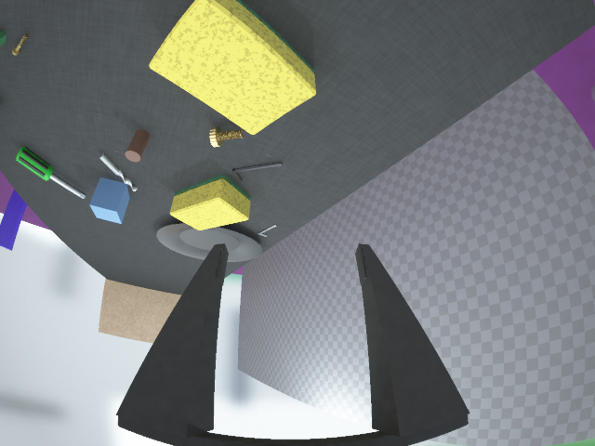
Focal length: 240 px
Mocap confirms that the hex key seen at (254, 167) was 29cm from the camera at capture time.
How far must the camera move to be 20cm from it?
9cm
